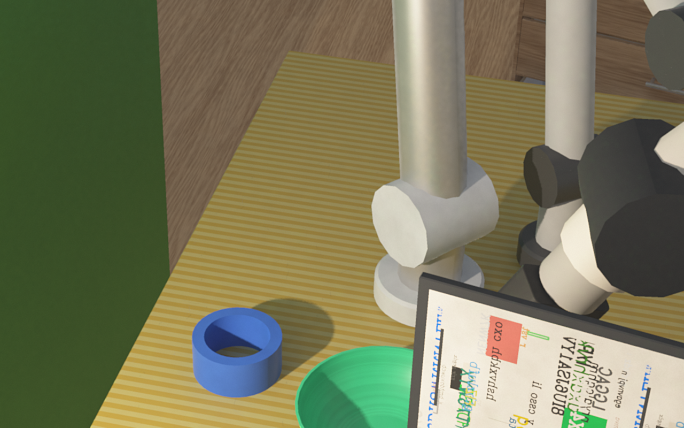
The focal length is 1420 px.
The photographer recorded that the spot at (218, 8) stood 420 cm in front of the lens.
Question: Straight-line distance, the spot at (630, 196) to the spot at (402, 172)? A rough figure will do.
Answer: 59 cm

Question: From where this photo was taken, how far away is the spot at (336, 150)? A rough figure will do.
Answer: 218 cm

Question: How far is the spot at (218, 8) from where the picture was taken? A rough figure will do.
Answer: 420 cm

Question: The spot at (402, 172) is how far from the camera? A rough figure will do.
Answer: 178 cm

